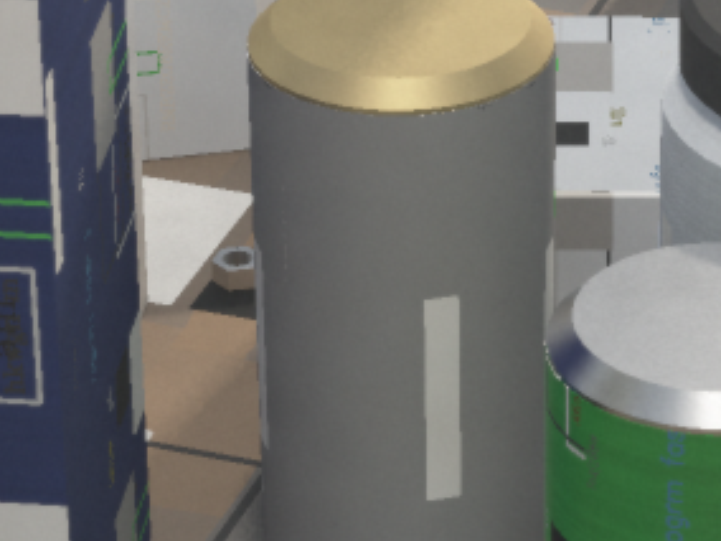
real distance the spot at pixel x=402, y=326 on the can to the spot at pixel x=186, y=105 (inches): 9
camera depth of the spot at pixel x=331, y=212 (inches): 31
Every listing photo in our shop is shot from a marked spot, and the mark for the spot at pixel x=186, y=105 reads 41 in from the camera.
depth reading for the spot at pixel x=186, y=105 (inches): 41
